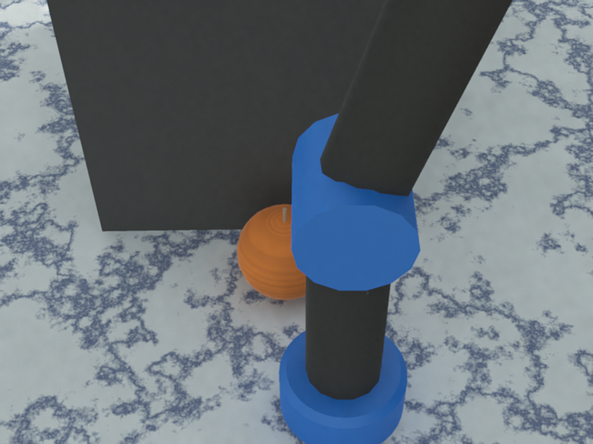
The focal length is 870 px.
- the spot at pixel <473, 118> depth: 68 centimeters
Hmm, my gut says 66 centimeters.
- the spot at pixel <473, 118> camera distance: 68 centimeters
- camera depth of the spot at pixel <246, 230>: 53 centimeters
